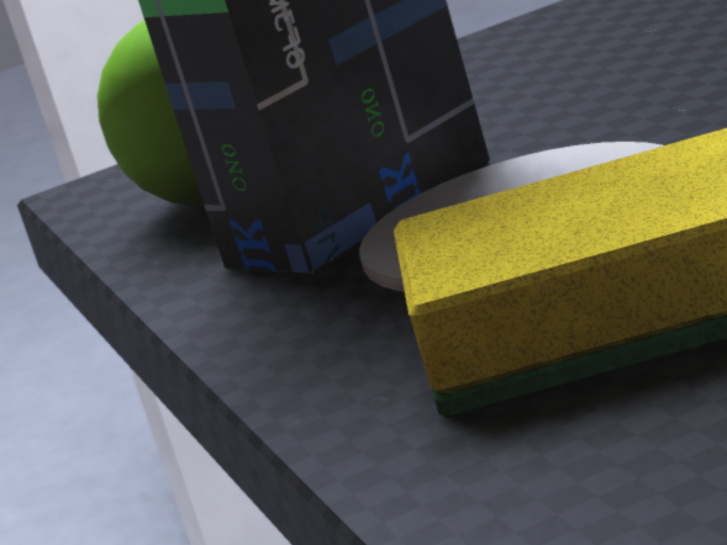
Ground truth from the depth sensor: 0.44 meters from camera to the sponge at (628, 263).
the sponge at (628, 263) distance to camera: 0.44 meters
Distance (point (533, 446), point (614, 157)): 0.16 meters
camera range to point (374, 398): 0.47 meters
